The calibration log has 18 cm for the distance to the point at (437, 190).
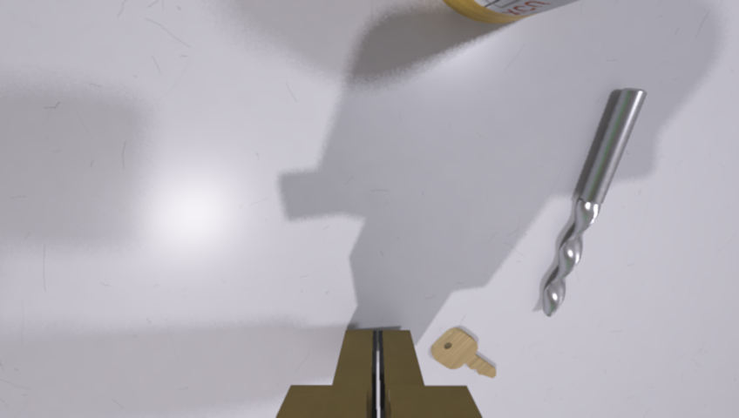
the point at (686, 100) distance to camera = 18 cm
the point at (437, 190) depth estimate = 18 cm
